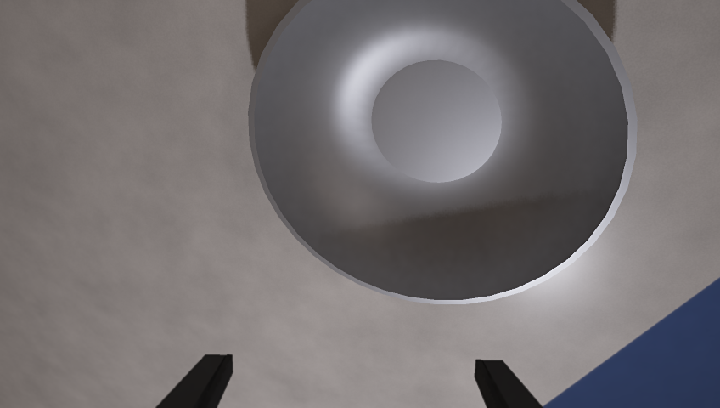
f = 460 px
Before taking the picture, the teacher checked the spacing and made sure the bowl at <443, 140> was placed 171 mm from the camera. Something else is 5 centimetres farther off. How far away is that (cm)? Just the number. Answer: 22.1
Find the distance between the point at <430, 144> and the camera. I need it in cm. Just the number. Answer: 17.3
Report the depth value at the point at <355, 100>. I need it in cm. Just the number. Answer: 17.1
